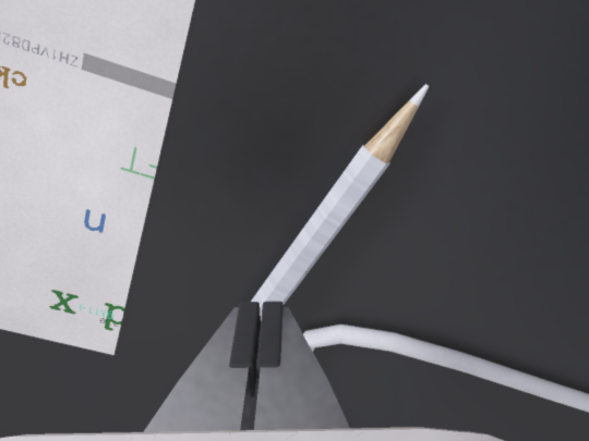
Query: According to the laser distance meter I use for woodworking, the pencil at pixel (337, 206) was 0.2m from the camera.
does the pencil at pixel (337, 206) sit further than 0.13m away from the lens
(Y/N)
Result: Y
